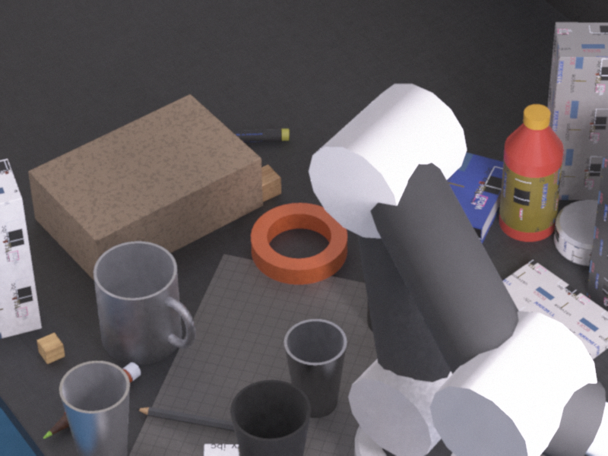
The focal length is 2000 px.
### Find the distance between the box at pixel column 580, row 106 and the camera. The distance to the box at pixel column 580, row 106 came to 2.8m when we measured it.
You said it's 2.8m.

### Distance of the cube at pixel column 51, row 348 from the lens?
The depth is 2.69m.

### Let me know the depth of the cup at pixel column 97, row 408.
That's 2.57m.

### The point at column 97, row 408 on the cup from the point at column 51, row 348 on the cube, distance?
It comes to 0.16m.

